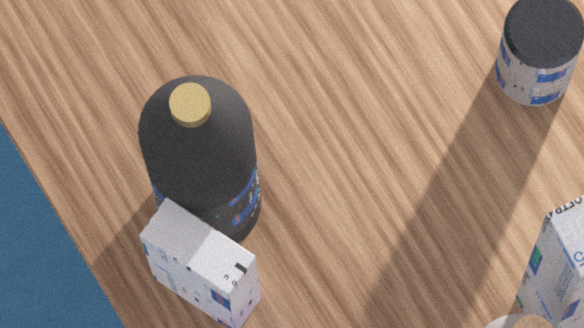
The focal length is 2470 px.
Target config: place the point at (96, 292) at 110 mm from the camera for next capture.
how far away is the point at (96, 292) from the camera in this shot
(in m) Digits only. 2.97
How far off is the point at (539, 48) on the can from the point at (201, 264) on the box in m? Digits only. 0.33
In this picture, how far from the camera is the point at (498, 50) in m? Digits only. 2.08
